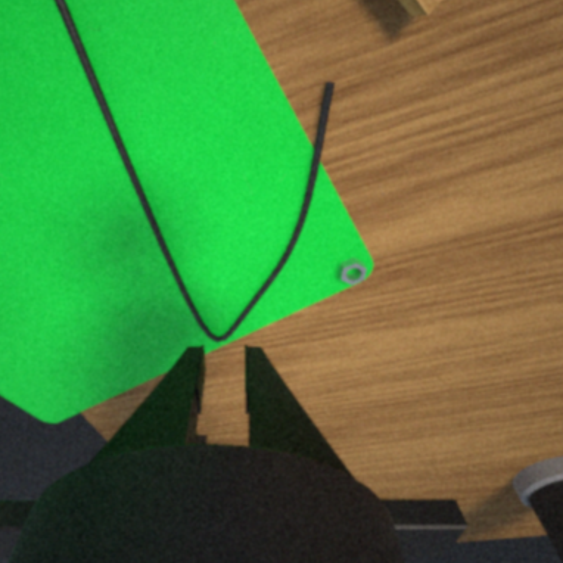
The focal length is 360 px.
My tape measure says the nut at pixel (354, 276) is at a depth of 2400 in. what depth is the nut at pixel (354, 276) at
About 10.6 in, going by the photo. Is 2400 in a typo?

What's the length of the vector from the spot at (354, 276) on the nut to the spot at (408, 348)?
3.8 in

